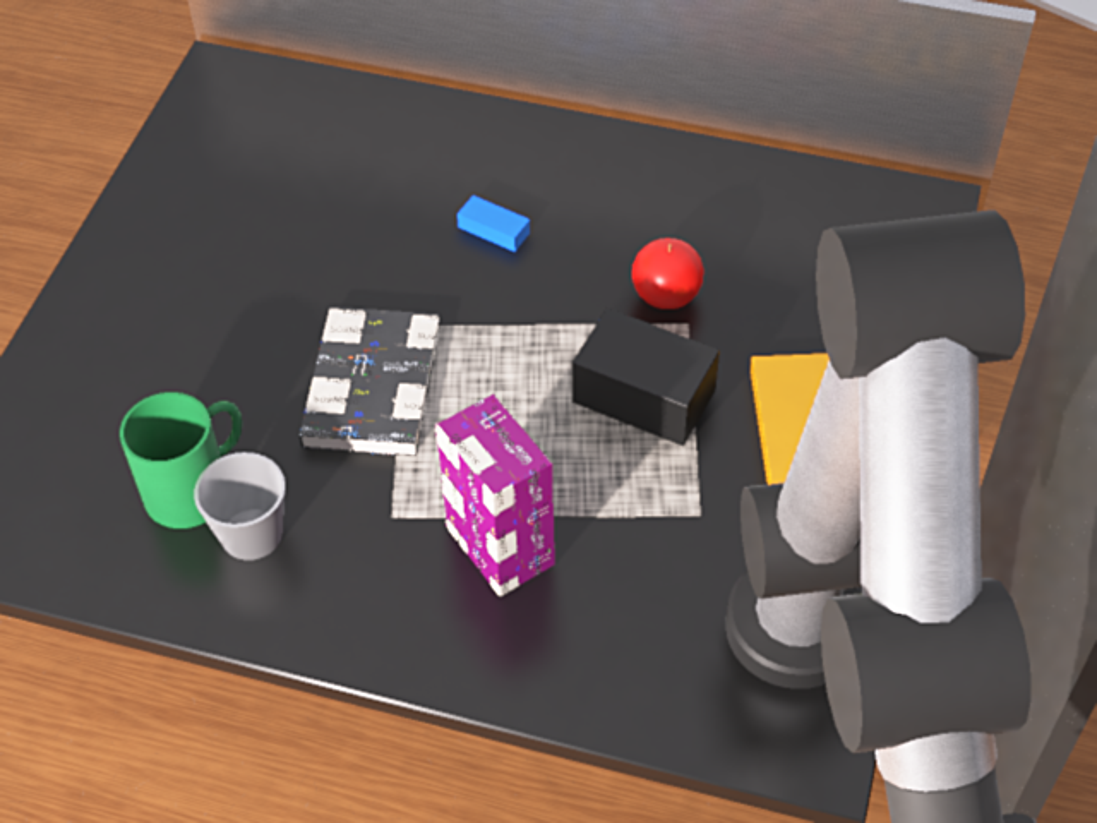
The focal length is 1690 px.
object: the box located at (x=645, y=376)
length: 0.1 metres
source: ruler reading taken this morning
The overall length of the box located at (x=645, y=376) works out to 0.1 metres.
